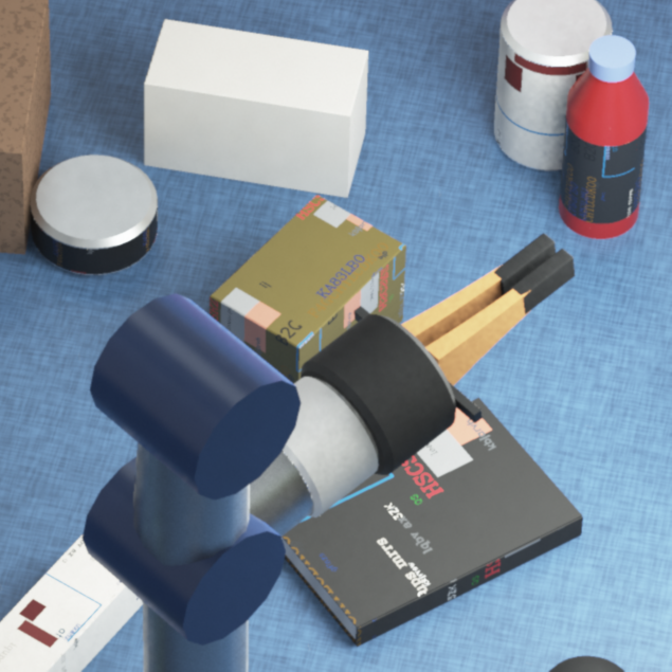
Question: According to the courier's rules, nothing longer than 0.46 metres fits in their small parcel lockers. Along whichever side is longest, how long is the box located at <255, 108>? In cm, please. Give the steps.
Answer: Depth: about 358.7 cm
Opposite edges: (144, 91), (364, 125)
Size in pixels = sqrt((364 - 144)^2 + (125 - 91)^2) = 223 px
Focal length: about 5350 px
Physical size = depth * size in pixels / focal length = 358.7 * 223 / 5350 = 15.0 cm
